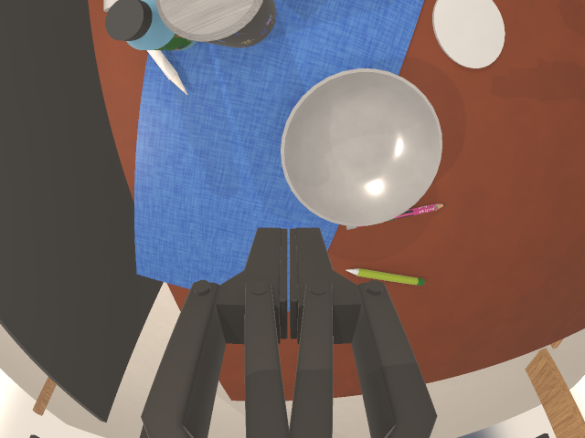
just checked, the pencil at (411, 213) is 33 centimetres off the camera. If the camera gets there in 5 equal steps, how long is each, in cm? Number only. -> 6.6
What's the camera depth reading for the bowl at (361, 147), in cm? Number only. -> 29.2
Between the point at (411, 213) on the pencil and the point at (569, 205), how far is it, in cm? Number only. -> 31.2
